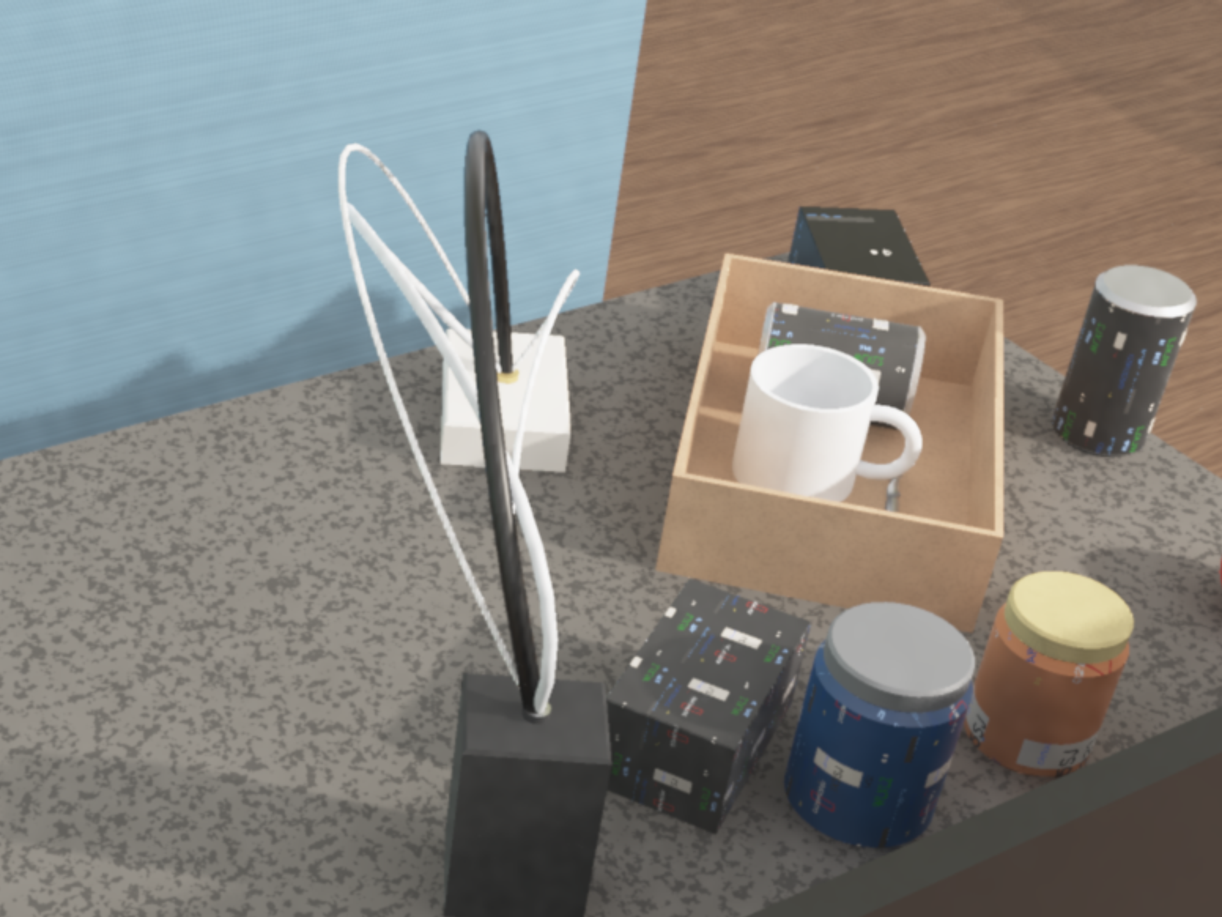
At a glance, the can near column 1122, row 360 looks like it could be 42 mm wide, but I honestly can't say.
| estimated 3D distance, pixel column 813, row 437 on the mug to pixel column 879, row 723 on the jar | 318 mm. |
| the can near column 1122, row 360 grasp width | 64 mm. |
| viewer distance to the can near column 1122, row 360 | 1330 mm. |
